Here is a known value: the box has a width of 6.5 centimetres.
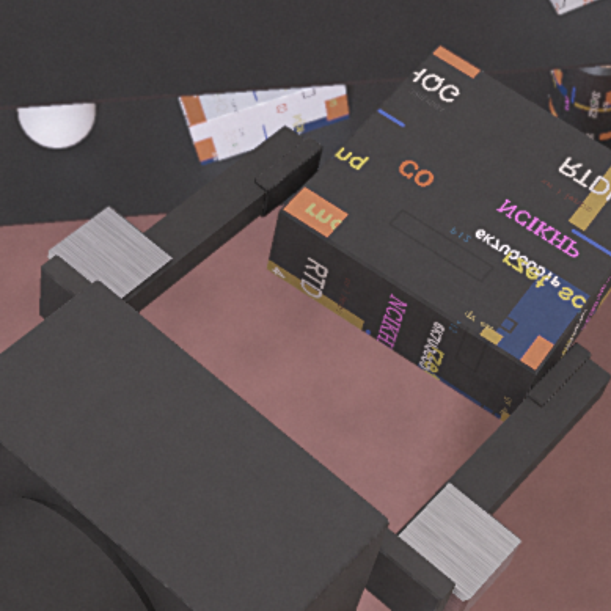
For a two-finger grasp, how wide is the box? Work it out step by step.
Real span = 6.5 cm (as stated)
So the width is 6.5 cm.
